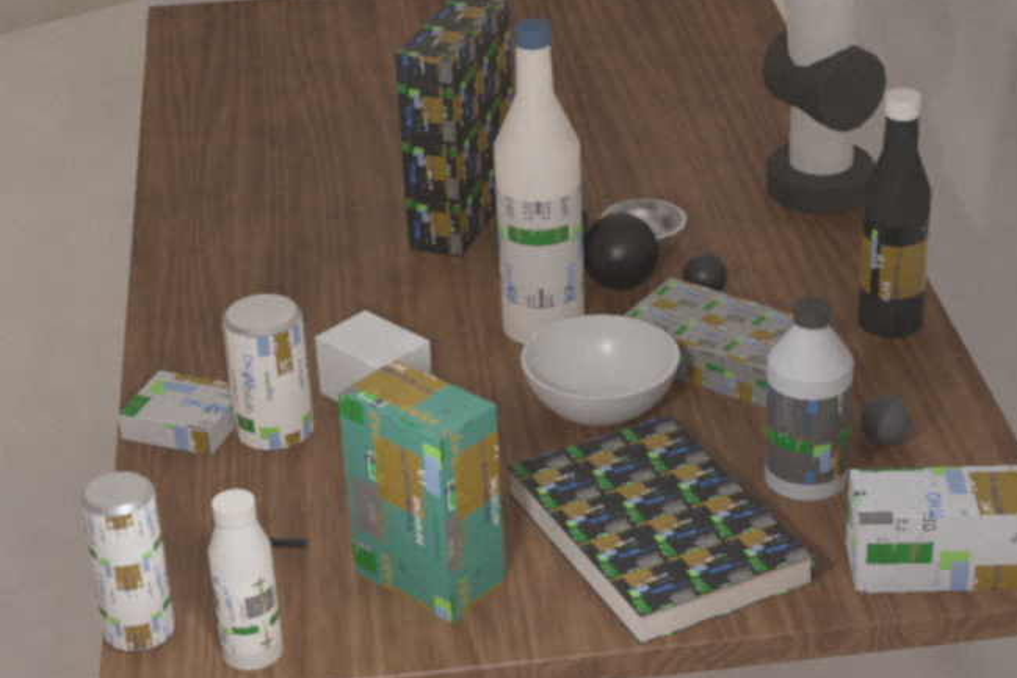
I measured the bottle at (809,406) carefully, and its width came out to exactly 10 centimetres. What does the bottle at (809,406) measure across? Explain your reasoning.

True size ≈ 10.0 cm (as stated)
No estimate is needed, so the answer is 10.0 cm.
